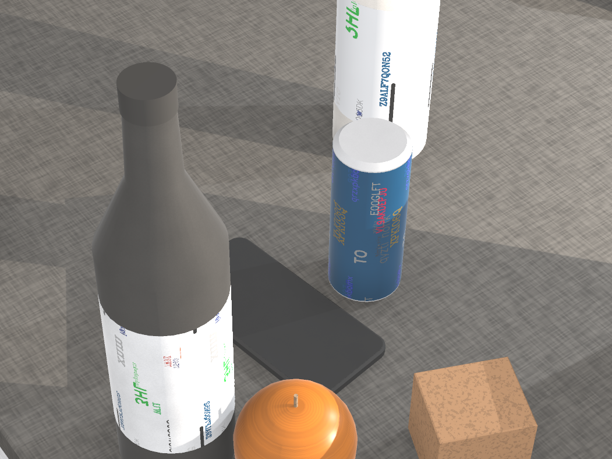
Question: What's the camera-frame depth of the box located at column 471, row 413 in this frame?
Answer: 85.5 cm

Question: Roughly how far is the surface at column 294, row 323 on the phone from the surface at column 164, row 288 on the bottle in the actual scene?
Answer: 23.4 cm

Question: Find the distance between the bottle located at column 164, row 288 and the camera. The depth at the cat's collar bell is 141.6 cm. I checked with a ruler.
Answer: 74.9 cm

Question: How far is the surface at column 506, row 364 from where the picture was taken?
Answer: 88.3 cm

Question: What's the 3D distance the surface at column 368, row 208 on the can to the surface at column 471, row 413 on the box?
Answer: 15.7 cm

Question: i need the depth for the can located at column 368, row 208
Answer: 92.6 cm

